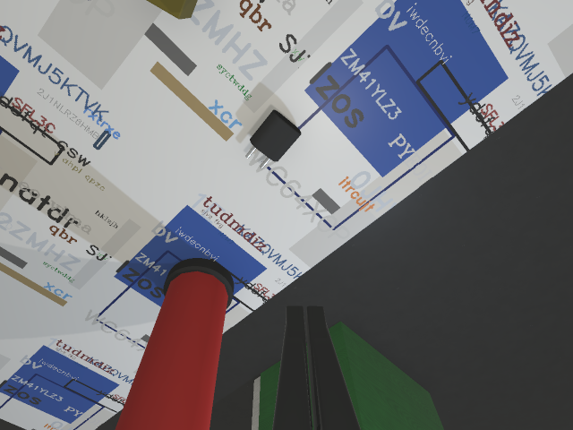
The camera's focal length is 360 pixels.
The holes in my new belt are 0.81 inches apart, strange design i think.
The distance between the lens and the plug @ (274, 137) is 14.4 inches.
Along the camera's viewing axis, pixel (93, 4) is 12.7 inches out.
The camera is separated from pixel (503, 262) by 58.1 inches.
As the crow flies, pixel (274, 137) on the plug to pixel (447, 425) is 89.8 inches.
